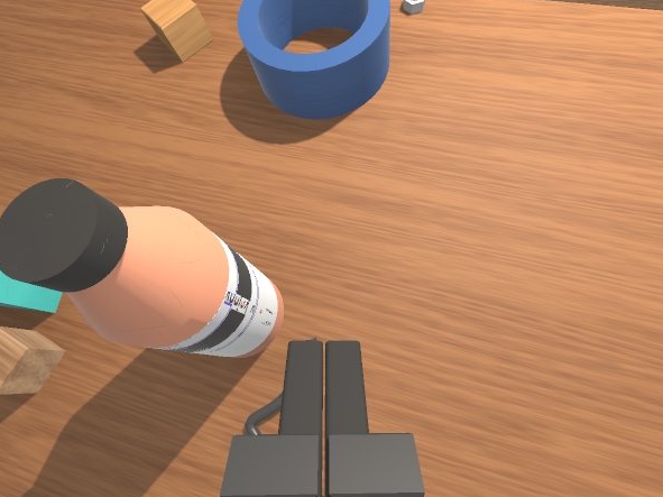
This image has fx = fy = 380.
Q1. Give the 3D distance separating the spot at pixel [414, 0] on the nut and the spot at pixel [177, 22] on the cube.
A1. about 0.189m

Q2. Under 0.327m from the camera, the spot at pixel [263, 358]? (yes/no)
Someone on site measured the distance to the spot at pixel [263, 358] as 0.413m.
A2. no

